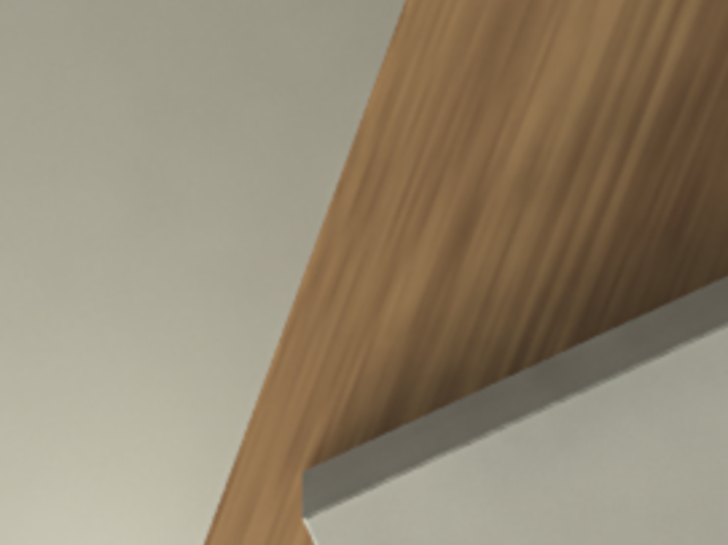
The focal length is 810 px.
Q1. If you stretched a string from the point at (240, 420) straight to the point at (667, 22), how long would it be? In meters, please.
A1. 0.879

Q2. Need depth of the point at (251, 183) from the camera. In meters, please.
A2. 1.073

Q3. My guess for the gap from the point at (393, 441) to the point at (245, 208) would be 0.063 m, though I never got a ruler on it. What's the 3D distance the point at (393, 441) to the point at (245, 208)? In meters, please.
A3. 0.864

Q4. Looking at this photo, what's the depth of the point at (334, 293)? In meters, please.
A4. 0.252

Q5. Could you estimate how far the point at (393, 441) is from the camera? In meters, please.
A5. 0.234

